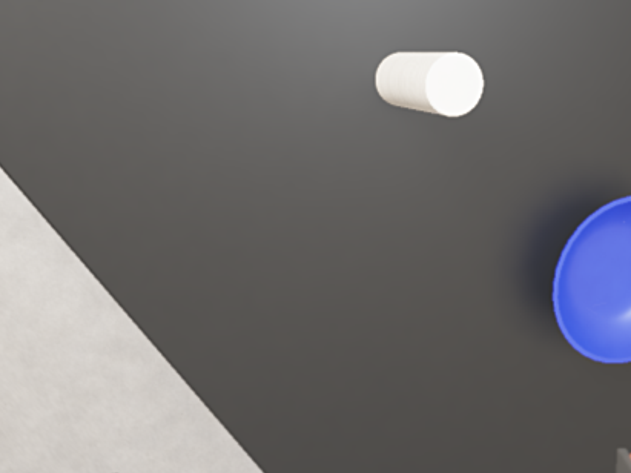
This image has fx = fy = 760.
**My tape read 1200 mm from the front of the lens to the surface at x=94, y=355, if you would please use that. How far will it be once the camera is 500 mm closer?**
700 mm

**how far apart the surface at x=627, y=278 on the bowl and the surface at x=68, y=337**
899 mm

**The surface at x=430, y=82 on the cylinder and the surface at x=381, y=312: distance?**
171 mm

